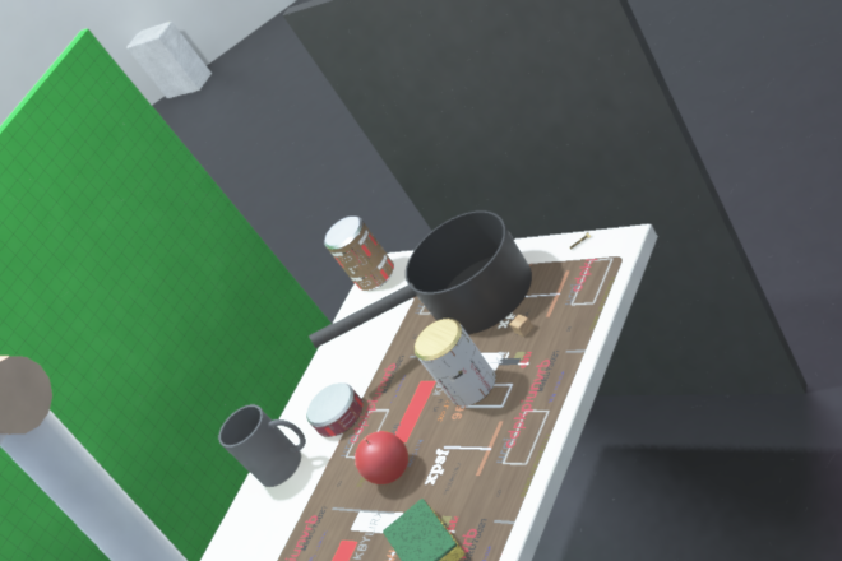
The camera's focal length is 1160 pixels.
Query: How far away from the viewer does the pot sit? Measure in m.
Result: 1.82 metres
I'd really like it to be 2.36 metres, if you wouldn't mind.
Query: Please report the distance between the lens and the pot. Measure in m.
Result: 1.82 metres
